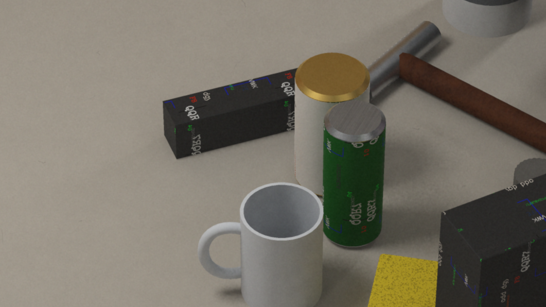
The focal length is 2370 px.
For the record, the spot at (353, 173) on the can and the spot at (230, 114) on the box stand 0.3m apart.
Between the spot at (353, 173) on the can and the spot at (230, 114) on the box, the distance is 0.3m.
